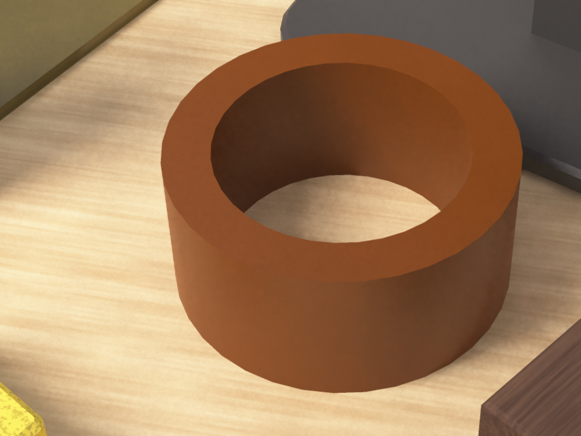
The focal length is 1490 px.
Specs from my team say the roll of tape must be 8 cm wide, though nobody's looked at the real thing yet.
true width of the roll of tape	10 cm
